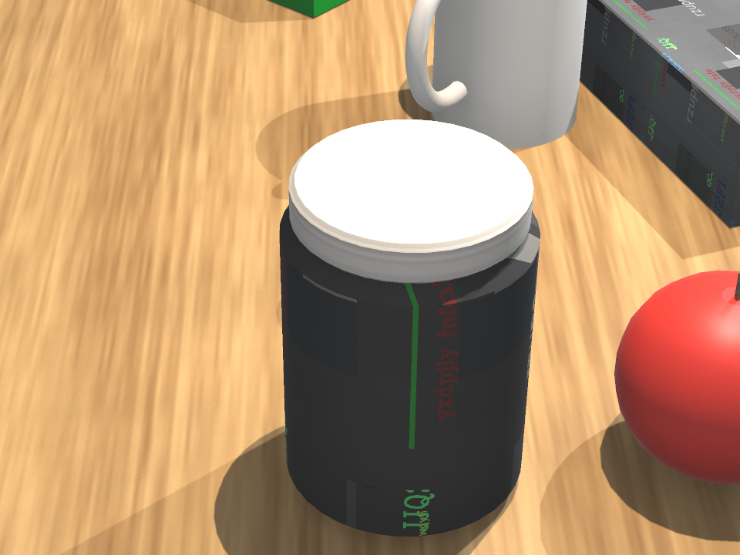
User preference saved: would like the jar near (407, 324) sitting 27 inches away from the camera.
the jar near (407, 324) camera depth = 20 inches
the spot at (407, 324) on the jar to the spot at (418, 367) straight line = 0.7 inches
